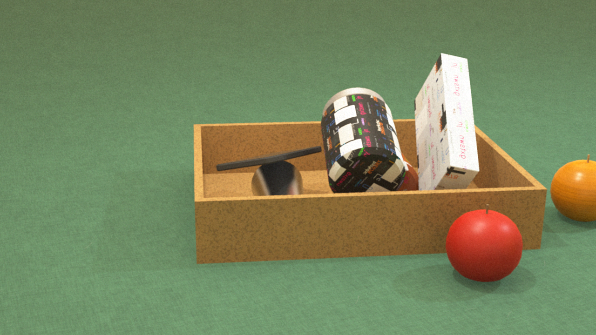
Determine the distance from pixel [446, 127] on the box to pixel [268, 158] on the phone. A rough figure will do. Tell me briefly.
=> Looks like 8 in.
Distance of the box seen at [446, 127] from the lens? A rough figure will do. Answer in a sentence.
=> Its depth is about 39 in.
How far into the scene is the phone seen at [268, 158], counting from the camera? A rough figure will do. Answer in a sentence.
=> The depth is 38 in.
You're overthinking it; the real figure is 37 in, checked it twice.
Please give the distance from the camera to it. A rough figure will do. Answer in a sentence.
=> The camera is 37 in from the phone seen at [268, 158].
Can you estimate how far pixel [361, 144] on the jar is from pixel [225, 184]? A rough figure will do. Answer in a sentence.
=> It comes to 11 in.
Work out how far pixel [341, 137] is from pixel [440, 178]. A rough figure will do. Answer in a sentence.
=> It comes to 5 in.
